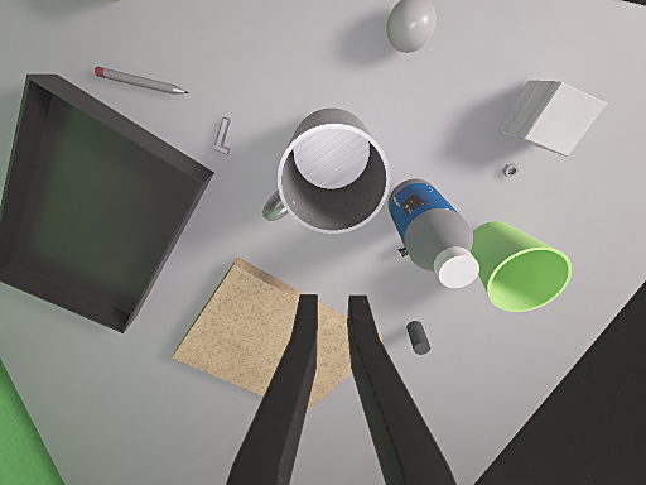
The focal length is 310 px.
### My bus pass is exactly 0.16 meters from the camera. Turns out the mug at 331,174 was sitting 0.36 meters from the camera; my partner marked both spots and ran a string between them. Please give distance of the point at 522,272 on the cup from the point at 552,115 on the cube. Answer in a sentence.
It comes to 0.186 meters.

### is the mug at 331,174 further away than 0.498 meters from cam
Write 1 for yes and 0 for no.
0

